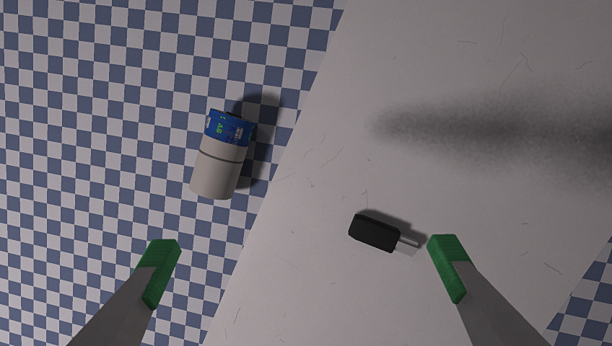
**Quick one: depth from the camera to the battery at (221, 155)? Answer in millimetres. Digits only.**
173

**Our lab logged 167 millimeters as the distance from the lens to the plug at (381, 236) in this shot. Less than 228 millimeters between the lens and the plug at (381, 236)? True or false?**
true

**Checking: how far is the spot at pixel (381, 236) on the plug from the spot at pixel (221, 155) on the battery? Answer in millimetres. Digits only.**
117

